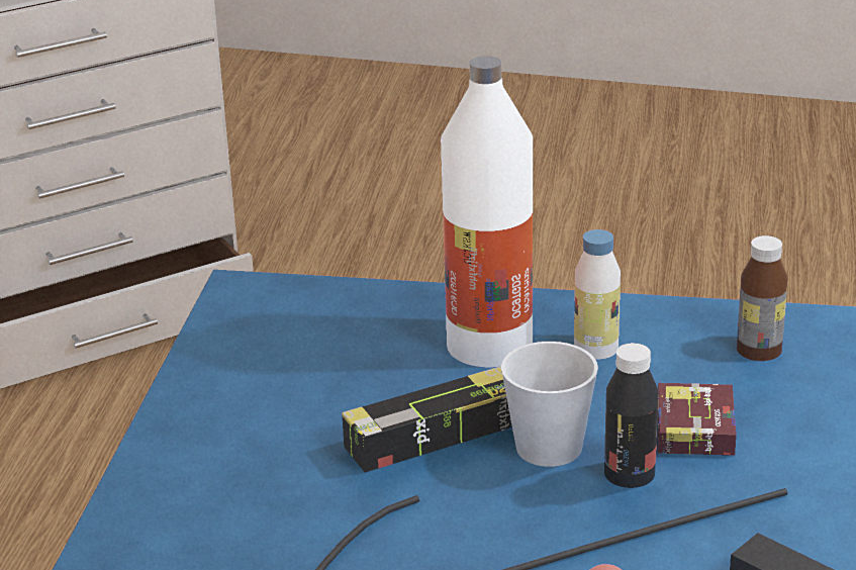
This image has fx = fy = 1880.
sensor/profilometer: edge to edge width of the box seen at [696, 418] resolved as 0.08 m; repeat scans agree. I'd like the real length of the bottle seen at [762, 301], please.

0.15 m

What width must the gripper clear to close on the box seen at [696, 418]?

0.08 m

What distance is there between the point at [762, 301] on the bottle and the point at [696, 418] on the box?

0.18 m

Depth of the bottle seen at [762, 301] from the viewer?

2.09 m

